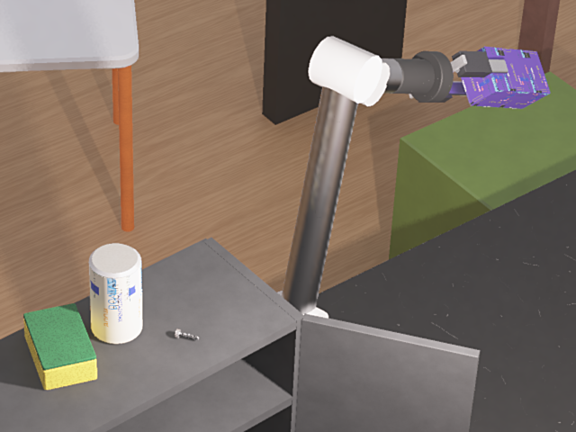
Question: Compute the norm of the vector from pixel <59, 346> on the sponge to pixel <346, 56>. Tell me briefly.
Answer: About 0.55 meters, straight-line.

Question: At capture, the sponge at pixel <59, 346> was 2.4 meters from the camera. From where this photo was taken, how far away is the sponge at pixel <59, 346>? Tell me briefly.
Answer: According to the information above, 2.4 meters.

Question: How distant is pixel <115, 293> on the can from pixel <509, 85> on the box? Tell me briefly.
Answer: 0.84 meters

